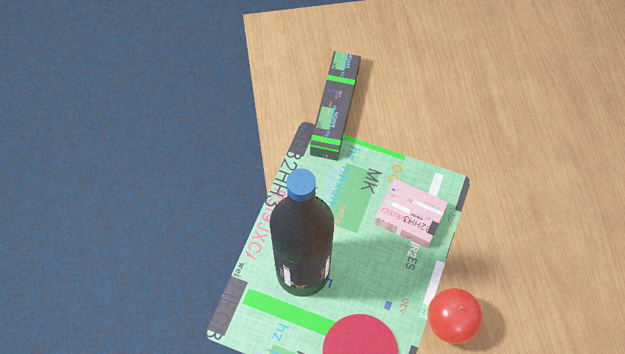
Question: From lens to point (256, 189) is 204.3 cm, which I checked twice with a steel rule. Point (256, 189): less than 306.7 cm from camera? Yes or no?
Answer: Yes.

